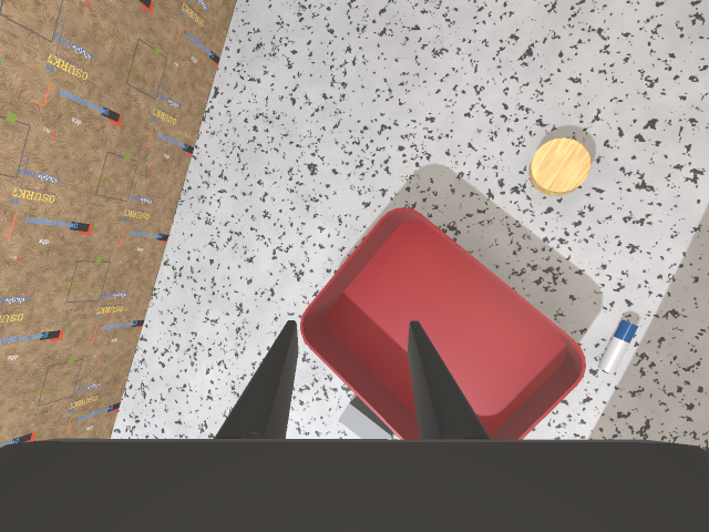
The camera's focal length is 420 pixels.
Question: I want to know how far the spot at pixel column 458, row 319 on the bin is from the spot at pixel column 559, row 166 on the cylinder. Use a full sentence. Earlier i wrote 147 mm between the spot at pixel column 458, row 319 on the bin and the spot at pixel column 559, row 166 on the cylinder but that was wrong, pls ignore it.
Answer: The 3D distance between the spot at pixel column 458, row 319 on the bin and the spot at pixel column 559, row 166 on the cylinder comes to 177 mm.

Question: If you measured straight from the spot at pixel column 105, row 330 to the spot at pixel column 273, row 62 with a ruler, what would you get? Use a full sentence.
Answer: Measured point to point, the spot at pixel column 105, row 330 and the spot at pixel column 273, row 62 are 505 mm apart.

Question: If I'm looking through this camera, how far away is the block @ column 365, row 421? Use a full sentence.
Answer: The z-distance from the camera to the block @ column 365, row 421 is 431 mm.

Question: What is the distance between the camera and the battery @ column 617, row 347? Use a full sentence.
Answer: The z-distance from the camera to the battery @ column 617, row 347 is 386 mm.

